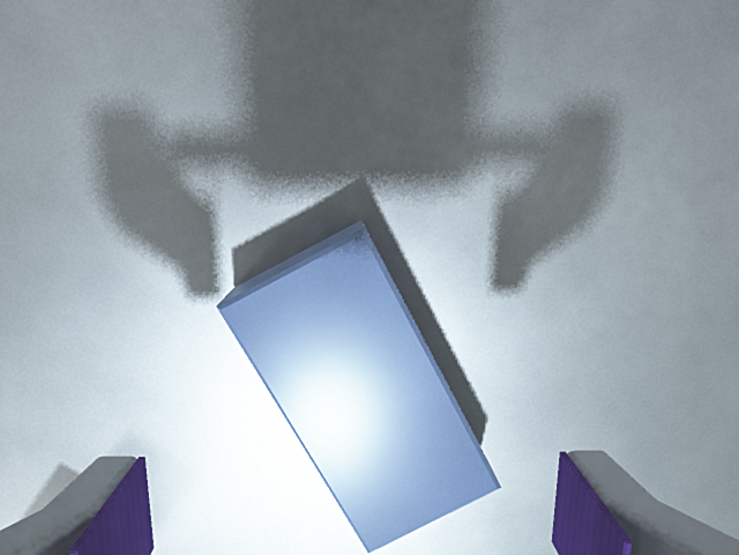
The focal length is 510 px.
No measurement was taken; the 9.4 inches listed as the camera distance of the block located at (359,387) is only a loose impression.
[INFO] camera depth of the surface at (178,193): 6.4 inches
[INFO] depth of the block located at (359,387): 6 inches
